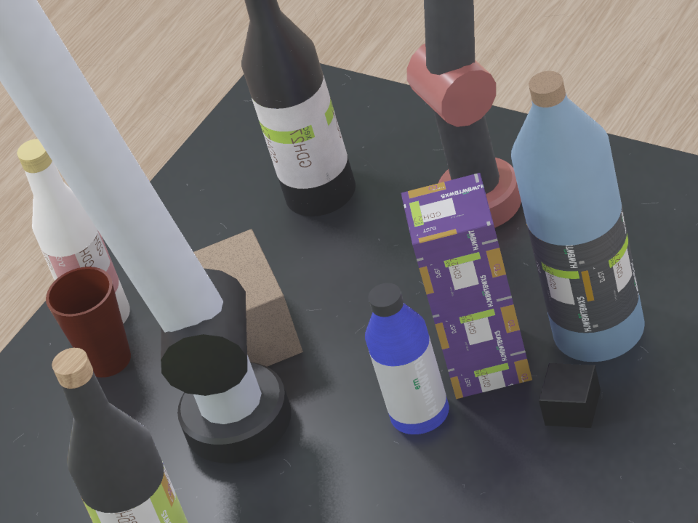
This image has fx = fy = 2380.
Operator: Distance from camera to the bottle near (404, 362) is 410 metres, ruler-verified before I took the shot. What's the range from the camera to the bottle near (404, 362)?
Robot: I think there's been a mix-up: it looks like 2.15 metres, not 410 metres.
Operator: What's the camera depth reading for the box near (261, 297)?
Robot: Approximately 2.28 metres.
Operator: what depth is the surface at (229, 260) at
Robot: Approximately 2.33 metres.
